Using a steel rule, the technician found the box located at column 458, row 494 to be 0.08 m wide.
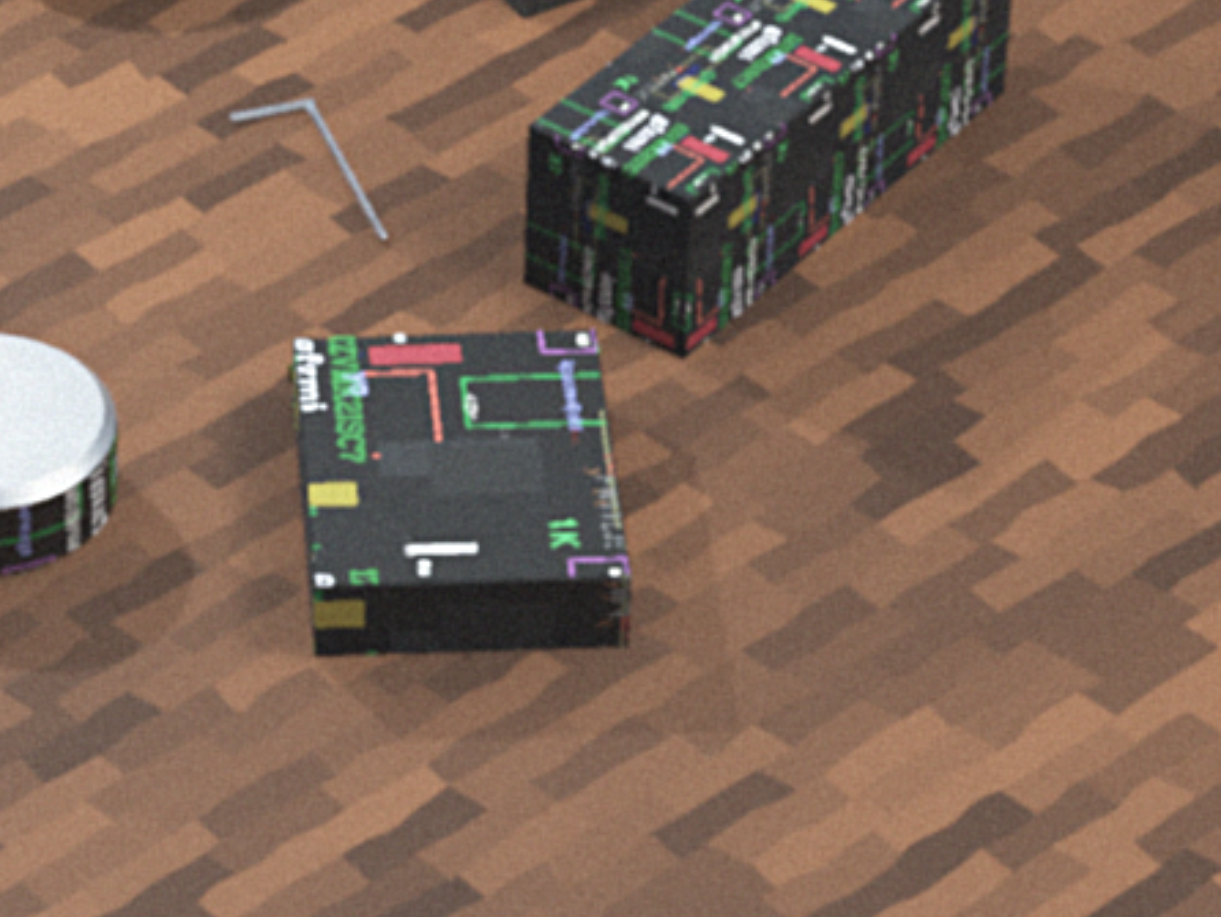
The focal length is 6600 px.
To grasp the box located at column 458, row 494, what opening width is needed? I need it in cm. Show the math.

Actual size = 8.0 cm (as stated)
Answer: 8.0 cm
